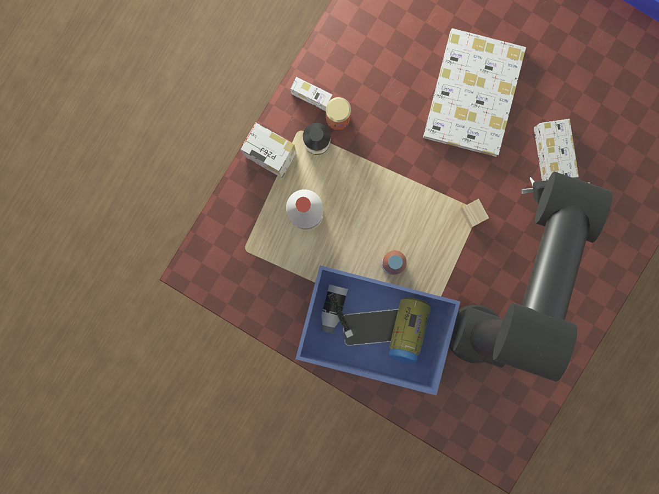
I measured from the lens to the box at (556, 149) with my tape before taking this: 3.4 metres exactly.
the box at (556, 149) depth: 3.4 metres
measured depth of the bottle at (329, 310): 3.43 metres
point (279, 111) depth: 3.51 metres
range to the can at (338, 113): 3.32 metres
